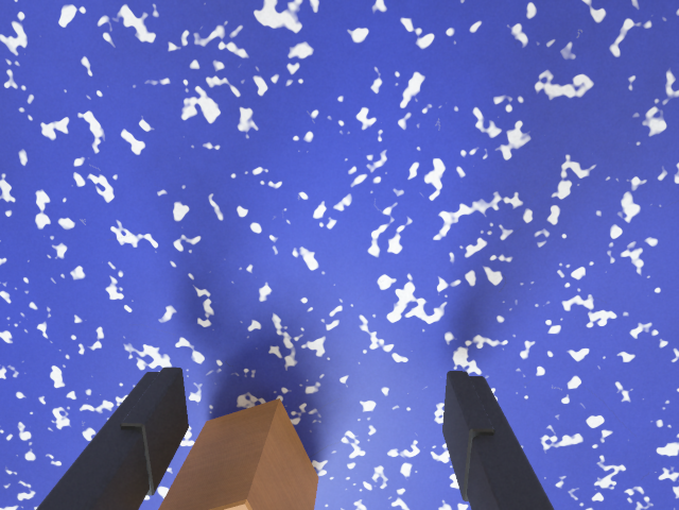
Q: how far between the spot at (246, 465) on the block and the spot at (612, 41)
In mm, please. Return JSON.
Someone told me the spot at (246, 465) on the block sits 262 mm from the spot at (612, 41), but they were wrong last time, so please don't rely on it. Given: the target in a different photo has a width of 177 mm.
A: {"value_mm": 155}
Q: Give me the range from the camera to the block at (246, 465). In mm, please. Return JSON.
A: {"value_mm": 129}
